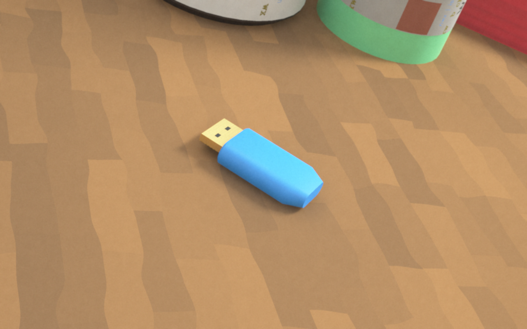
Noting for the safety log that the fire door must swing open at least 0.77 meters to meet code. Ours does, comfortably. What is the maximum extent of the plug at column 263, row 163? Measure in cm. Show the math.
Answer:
Distance ≈ 26.8 cm
Edges: (206, 129), (315, 196)
Size in pixels = √((315 - 206)² + (196 - 129)²) = 128 px
Focal length ≈ 830 px
Physical size = distance × size in pixels / focal length = 26.8 × 128 / 830 = 4.1 cm
